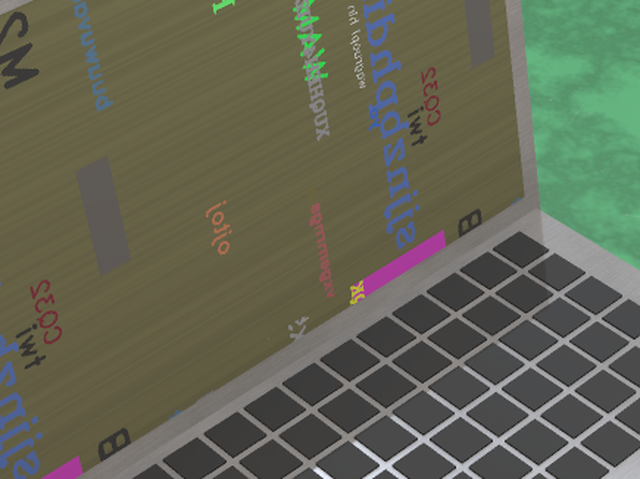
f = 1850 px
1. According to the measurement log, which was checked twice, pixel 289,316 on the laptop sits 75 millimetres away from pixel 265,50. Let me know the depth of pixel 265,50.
458 millimetres.
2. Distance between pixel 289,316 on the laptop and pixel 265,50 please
75 millimetres.
